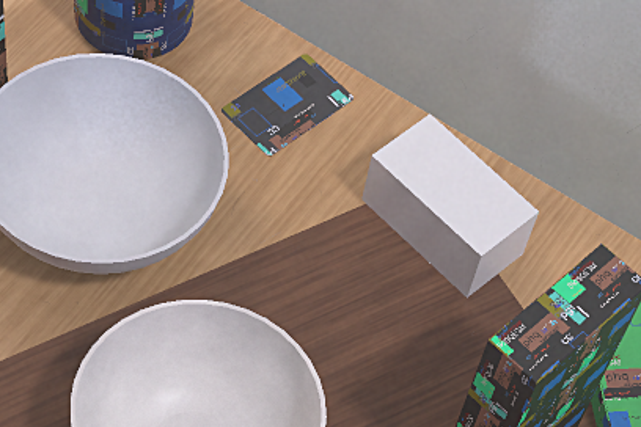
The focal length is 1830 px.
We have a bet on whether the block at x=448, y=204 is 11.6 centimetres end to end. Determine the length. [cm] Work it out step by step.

Distance from the camera ≈ 126.6 cm
Endpoints: (387, 146), (511, 262)
Size in pixels = √((511 − 387)² + (262 − 146)²) = 170 px
Physical size = distance from the camera × size in pixels / focal length = 126.6 × 170 / 1830 = 11.8 cm
